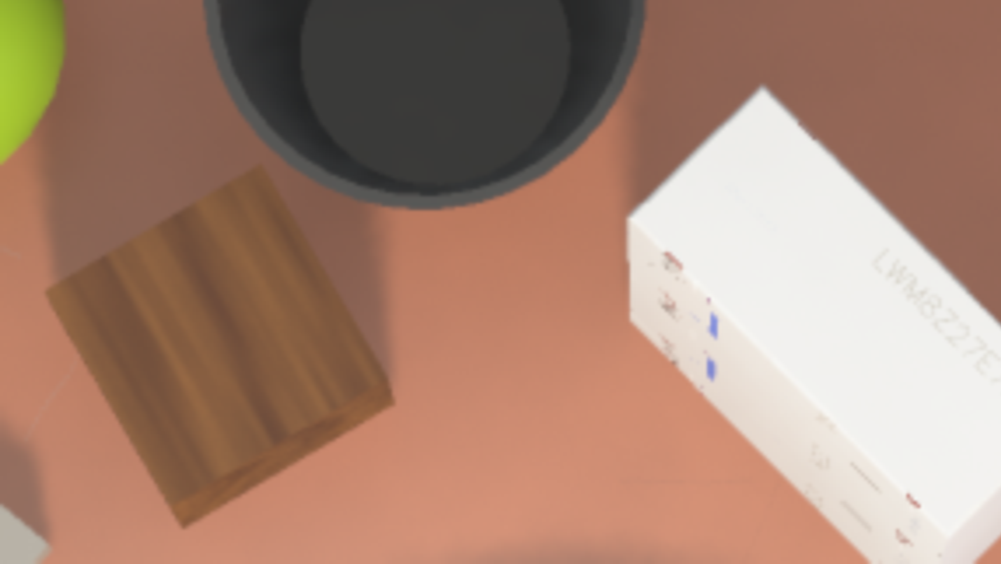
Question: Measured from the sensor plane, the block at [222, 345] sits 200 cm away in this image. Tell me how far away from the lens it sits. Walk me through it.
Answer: Distance from the camera = 200.0 cm (as stated)
No estimate is needed, so the answer is 200.0 cm.
